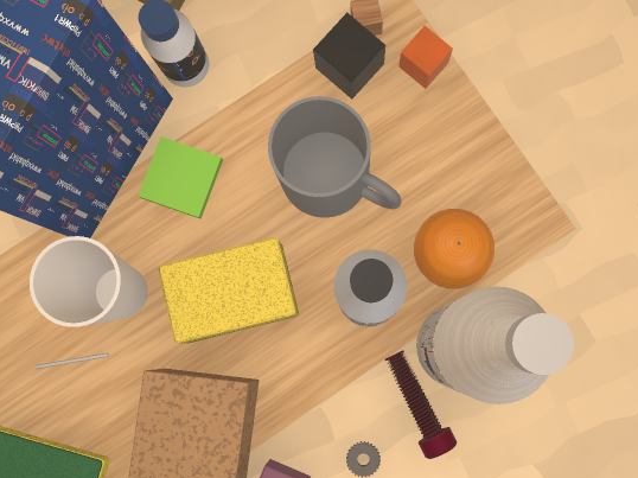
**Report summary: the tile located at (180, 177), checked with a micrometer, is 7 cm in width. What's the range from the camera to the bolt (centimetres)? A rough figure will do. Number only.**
72

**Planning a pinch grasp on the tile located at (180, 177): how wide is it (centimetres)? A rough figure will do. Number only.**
7

